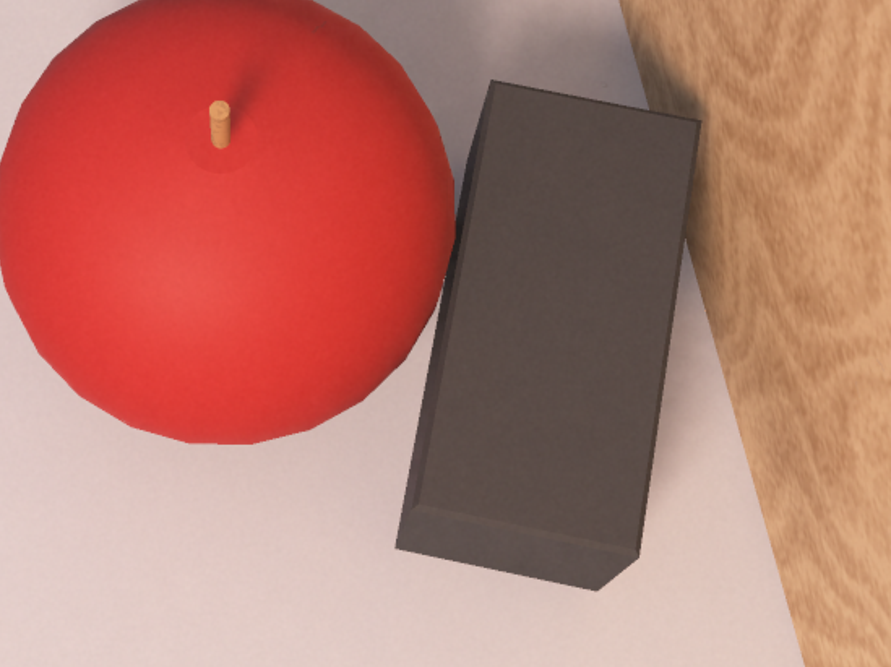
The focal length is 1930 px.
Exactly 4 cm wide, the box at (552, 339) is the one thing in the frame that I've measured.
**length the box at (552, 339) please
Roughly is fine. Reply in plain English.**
The longest visible dimension of the box at (552, 339) is 9 cm.

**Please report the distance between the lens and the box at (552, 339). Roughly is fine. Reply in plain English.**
Measured from the camera, the box at (552, 339) is 34 cm away.

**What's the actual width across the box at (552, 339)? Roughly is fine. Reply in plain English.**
The width across the box at (552, 339) works out to 4 cm.

